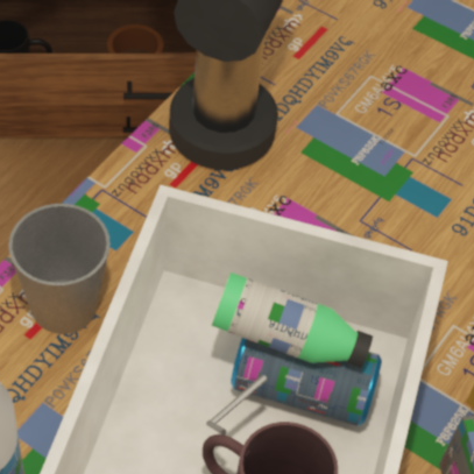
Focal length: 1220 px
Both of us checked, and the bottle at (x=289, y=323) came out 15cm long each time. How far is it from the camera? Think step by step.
Real size ~ 15.0 cm, as given
Edge pixels: (222, 299), (368, 352)
Apparent size = sqrt((368 - 222)**2 + (352 - 299)**2) = 155 px
Distance = focal length * real size / apparent size = 1220 * 15.0 / 155 = 118.1 cm
